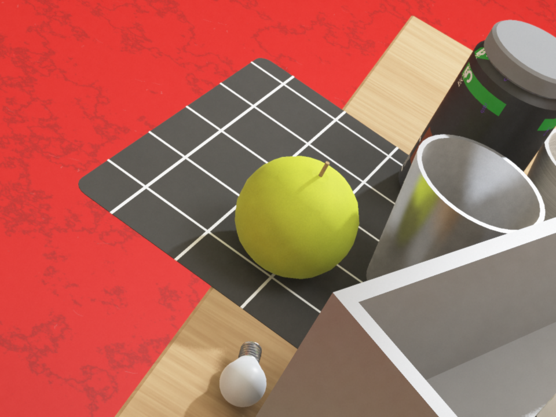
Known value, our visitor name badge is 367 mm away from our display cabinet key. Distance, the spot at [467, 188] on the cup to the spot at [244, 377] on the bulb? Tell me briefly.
About 217 mm, straight-line.

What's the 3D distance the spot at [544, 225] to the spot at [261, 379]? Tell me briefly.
Estimated: 176 mm.

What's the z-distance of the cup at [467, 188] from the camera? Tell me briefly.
Somewhere near 740 mm.

